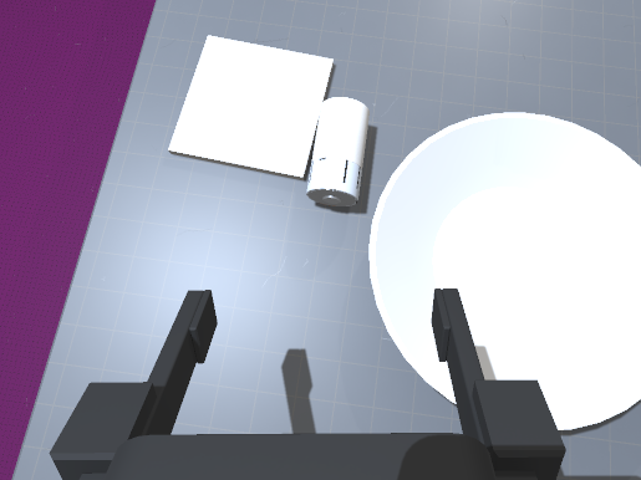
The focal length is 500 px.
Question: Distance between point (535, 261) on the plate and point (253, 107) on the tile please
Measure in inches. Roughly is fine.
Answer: 7

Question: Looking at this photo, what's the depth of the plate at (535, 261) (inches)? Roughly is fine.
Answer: 10

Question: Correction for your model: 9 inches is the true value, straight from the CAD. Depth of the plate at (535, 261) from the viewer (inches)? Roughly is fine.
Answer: 9

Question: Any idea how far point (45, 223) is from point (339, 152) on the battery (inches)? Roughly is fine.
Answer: 38

